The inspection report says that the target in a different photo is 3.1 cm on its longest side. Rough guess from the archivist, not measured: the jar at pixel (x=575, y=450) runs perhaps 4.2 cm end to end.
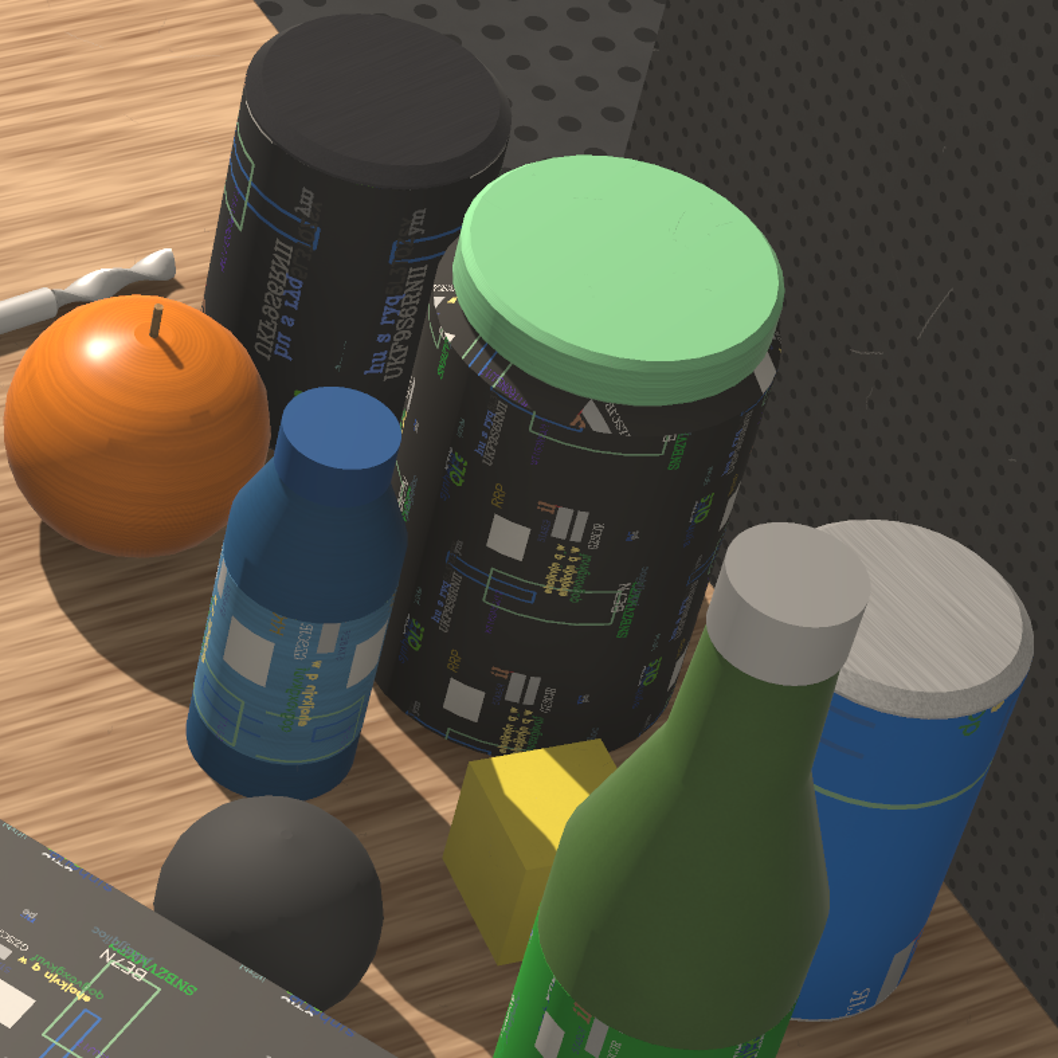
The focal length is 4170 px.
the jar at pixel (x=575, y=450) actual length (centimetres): 16.2
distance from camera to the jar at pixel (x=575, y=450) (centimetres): 103.2
